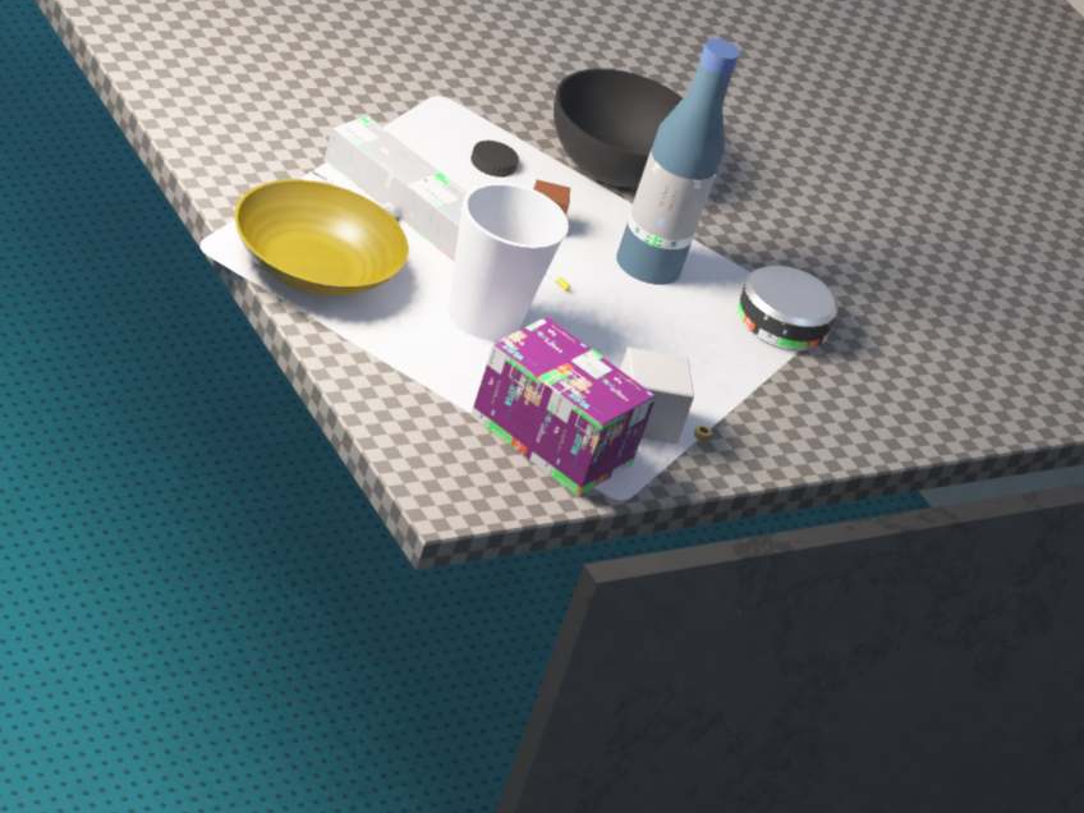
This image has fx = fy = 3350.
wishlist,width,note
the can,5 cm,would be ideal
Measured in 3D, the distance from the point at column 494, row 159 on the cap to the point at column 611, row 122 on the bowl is 15 cm.
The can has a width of 8 cm.
